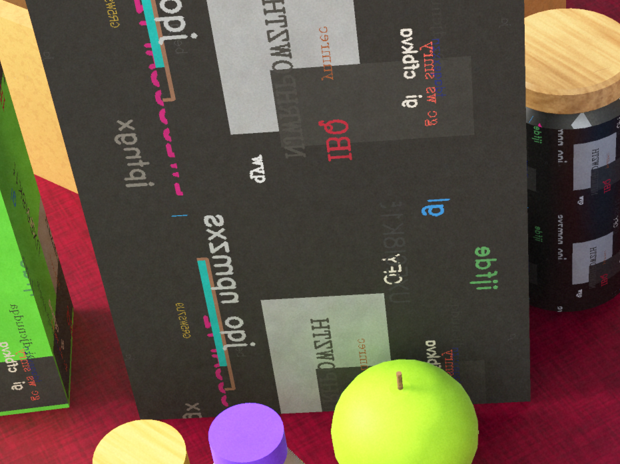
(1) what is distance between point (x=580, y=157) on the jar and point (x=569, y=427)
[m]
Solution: 0.132
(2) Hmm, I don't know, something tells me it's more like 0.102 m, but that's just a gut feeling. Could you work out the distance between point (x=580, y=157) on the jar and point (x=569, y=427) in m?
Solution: 0.132
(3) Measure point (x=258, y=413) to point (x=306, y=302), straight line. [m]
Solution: 0.118
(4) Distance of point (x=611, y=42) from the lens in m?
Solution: 0.762
